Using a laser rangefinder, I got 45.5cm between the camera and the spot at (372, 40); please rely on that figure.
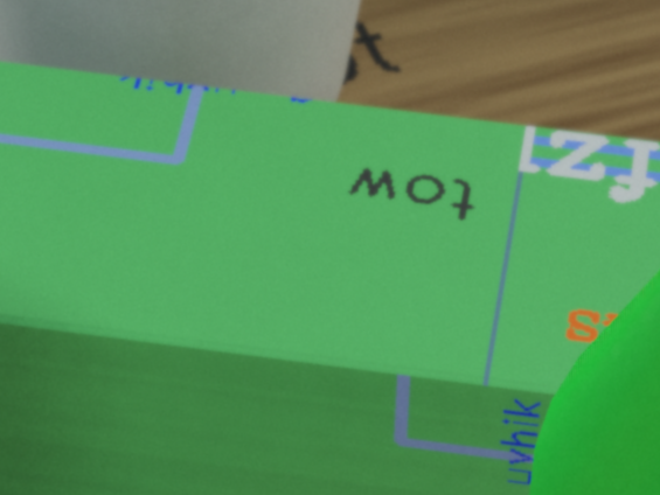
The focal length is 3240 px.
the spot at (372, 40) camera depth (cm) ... 45.5
